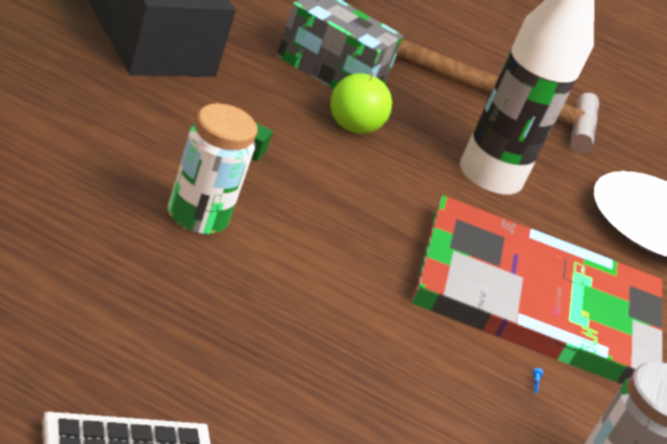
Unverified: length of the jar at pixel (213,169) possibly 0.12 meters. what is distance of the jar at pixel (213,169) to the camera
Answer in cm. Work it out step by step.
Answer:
True size ≈ 12.4 cm
Endpoints: (191, 231), (233, 106)
Size in pixels = √((233 − 191)² + (231 − 106)²) = 132 px
Focal length ≈ 1330 px
Distance from the camera = focal length × true size / size in pixels = 1330 × 12.4 / 132 = 124.9 cm
